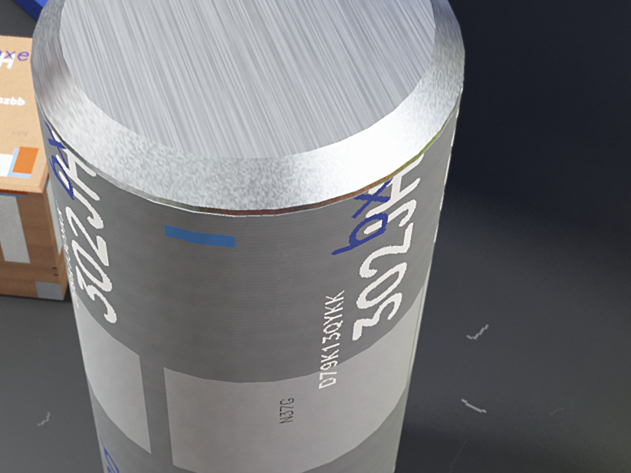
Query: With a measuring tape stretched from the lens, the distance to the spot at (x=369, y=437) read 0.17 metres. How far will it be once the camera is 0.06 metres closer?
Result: 0.11 metres
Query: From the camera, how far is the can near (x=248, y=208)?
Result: Approx. 0.122 metres
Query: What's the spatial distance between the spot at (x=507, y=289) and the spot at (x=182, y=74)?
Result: Approx. 0.143 metres
